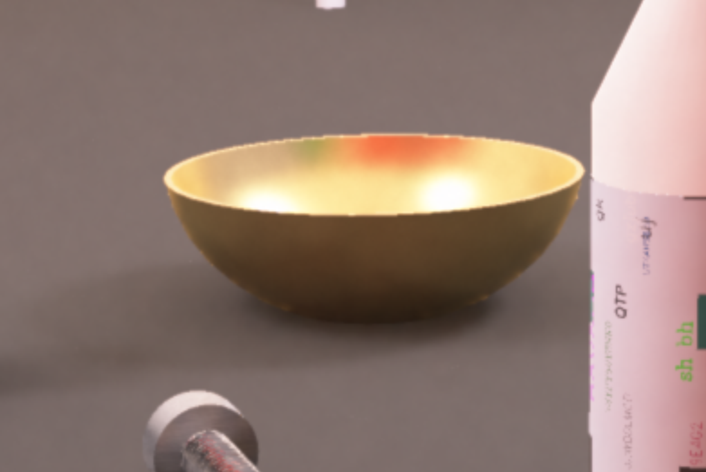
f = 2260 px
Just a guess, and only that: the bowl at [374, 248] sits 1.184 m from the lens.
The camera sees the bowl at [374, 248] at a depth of 0.976 m.
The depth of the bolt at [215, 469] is 0.751 m.
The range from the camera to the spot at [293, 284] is 1 m.
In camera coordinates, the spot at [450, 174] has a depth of 1.143 m.
